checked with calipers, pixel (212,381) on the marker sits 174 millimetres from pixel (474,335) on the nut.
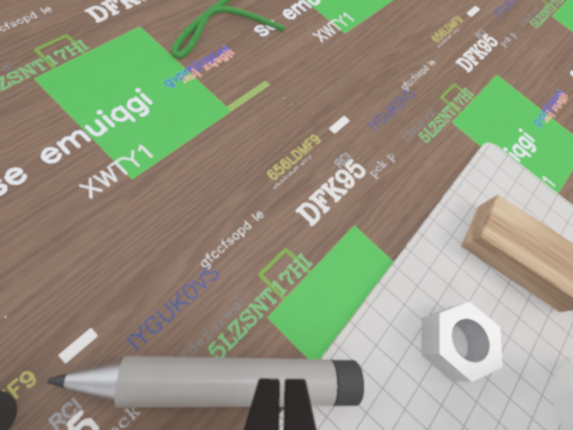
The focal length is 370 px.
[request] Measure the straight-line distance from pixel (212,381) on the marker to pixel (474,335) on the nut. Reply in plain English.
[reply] As the crow flies, pixel (212,381) on the marker to pixel (474,335) on the nut is 174 millimetres.
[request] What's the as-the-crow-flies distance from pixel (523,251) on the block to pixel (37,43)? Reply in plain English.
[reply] A straight line from pixel (523,251) on the block to pixel (37,43) would be 399 millimetres long.
